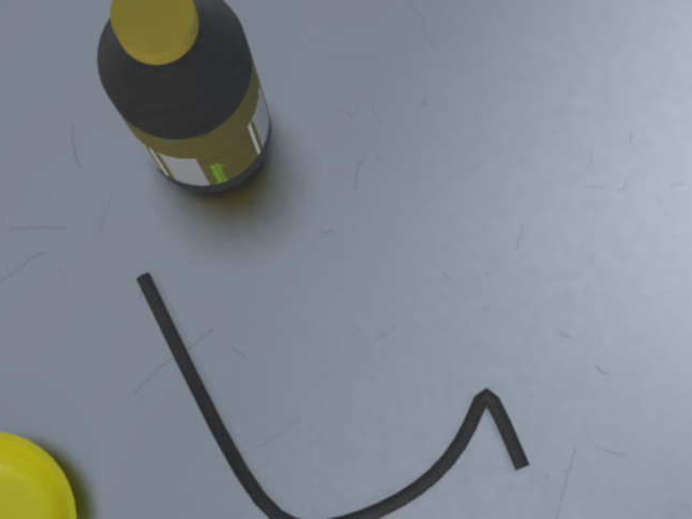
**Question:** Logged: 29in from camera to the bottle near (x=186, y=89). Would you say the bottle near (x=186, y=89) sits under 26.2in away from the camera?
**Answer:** no

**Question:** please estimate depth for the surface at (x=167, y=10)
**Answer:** 27.5in from the camera.

